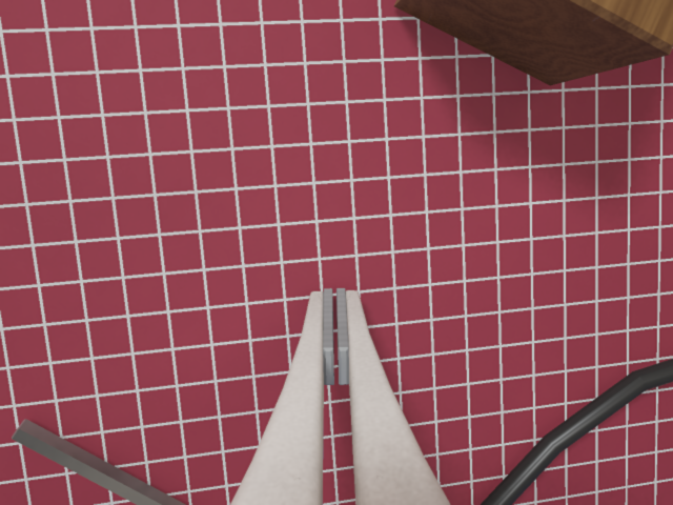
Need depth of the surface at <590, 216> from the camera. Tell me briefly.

13.9 centimeters from the camera.

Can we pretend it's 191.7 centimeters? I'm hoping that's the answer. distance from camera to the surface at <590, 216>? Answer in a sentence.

I'd estimate 13.9 centimeters.

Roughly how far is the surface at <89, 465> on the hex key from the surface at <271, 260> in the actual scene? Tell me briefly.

Roughly 5.7 centimeters in a straight line.

